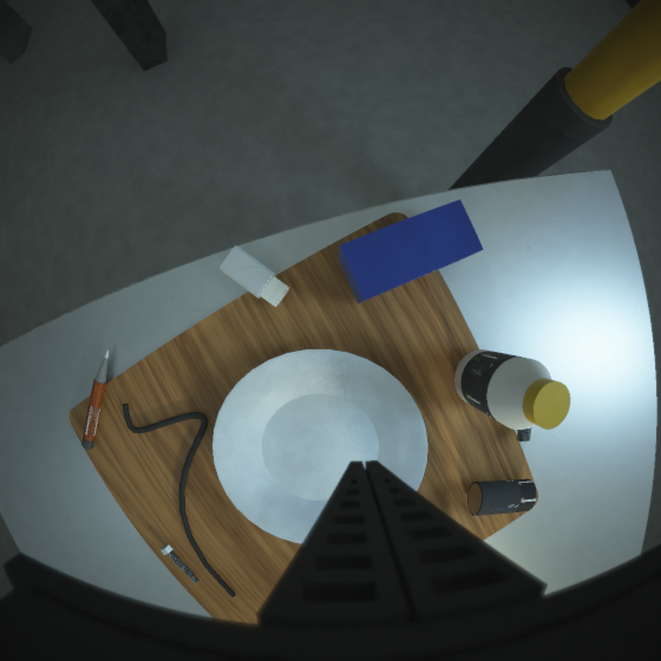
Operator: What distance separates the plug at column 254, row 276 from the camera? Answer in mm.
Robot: approx. 266 mm
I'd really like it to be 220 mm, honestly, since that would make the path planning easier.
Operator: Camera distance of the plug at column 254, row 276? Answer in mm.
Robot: approx. 266 mm
